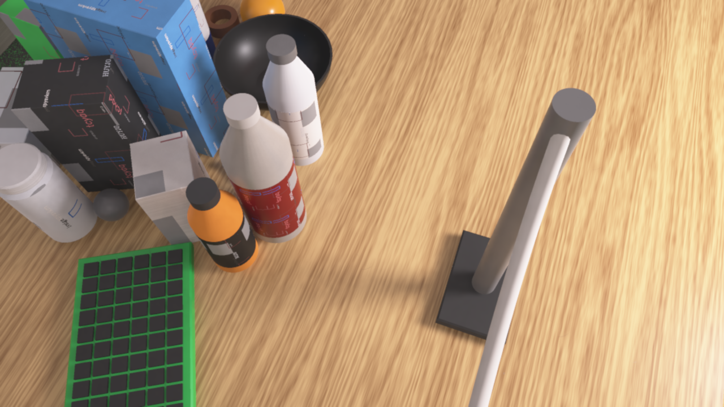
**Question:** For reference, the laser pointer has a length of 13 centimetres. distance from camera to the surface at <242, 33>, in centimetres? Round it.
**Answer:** I'd estimate 75 centimetres.

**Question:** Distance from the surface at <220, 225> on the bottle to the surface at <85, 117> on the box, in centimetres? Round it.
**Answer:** 18 centimetres or so.

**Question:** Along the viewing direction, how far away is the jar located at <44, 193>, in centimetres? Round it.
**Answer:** That's 56 centimetres.

